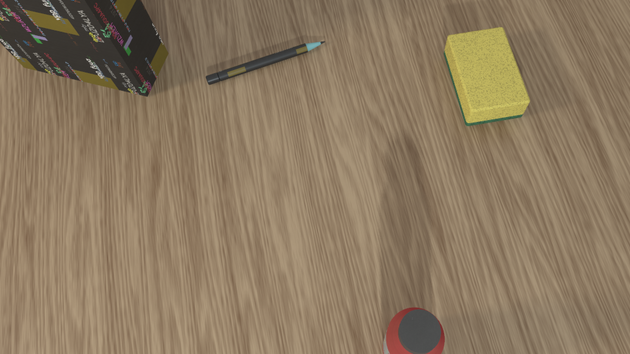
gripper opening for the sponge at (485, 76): 6.9 cm
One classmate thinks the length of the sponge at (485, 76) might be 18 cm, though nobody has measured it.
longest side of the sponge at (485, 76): 10.3 cm
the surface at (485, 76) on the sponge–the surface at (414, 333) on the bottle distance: 29.6 cm
